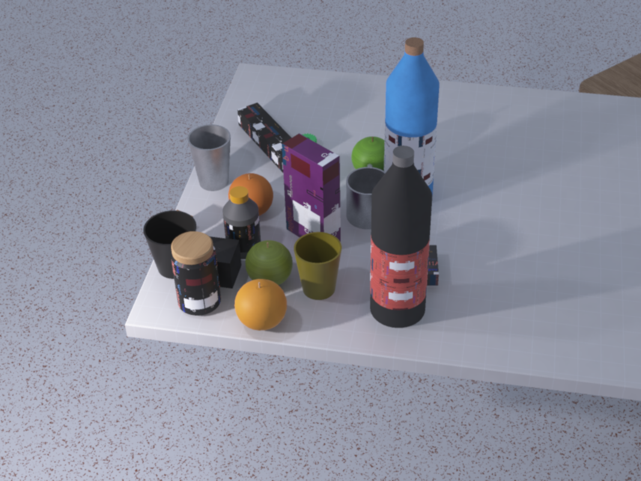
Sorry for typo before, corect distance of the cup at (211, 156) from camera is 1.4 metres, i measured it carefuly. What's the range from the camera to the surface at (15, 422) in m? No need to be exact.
approximately 1.8 metres
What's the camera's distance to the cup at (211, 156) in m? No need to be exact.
1.4 metres
